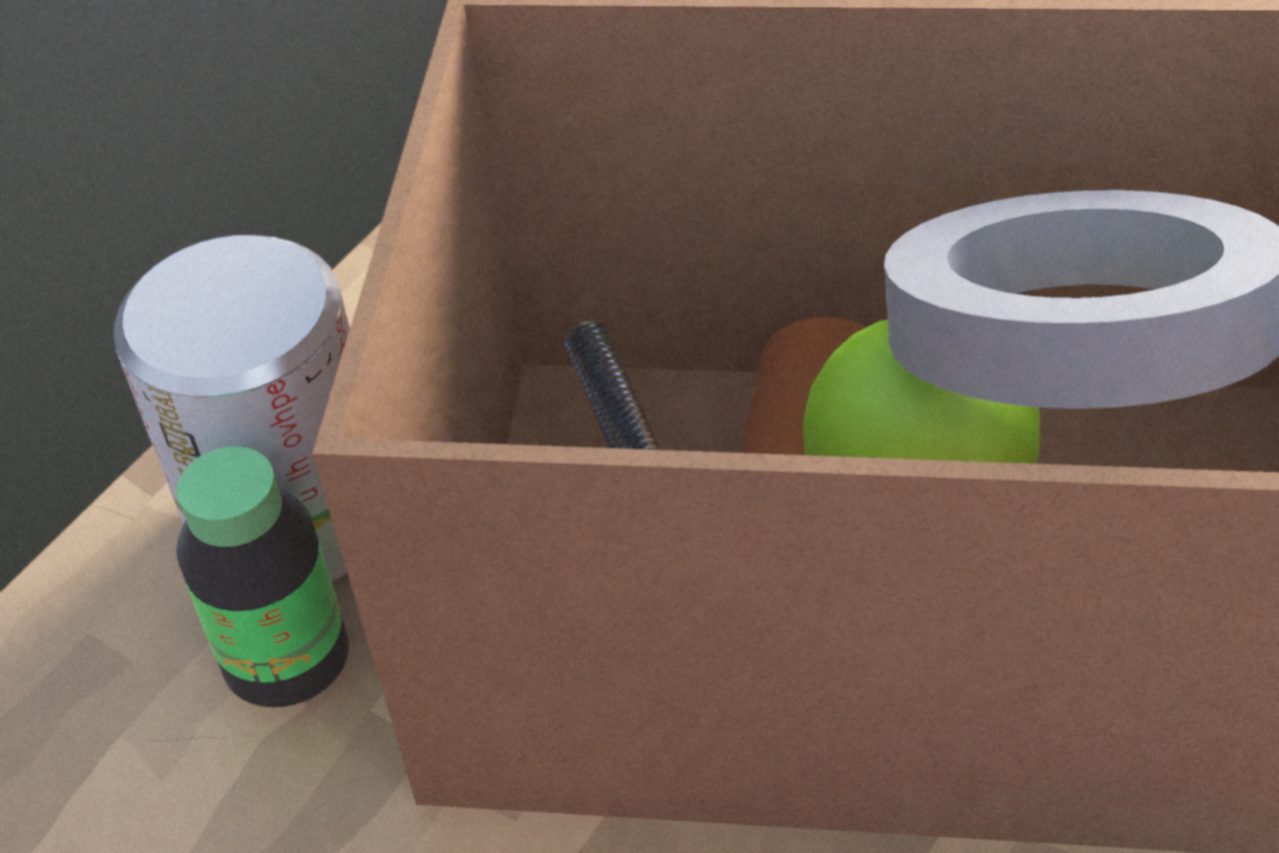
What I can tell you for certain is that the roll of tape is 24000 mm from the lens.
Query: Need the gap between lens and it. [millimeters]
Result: I think there's been a mix-up: it looks like 500 mm, not 24000 mm.
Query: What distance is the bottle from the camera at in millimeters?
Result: 610 mm
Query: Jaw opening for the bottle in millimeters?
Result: 43 mm
